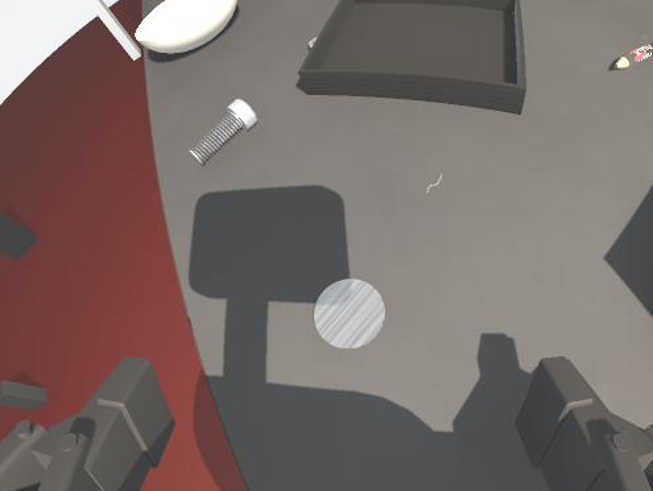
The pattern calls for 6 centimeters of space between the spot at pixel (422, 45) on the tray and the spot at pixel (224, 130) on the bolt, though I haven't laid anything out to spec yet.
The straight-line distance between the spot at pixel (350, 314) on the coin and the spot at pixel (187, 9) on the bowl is 27.8 centimeters.
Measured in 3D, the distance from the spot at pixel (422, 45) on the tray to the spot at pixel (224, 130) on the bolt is 11 centimeters.
